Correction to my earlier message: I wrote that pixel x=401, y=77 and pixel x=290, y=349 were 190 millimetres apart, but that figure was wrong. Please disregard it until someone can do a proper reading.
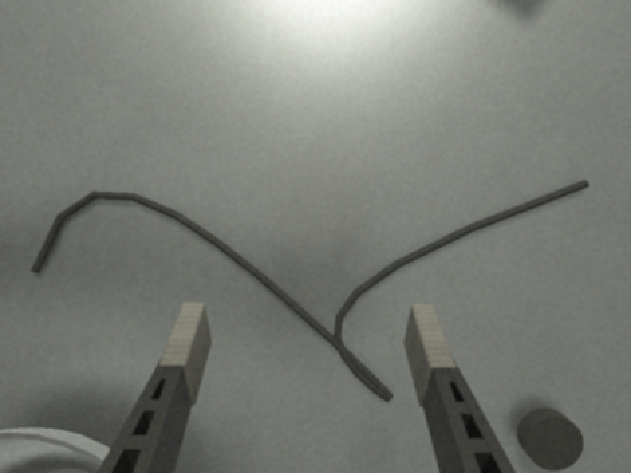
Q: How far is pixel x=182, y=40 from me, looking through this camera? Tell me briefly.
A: Maybe 227 millimetres.
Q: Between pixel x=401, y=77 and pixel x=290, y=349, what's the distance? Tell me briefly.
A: Straight line: 173 millimetres.
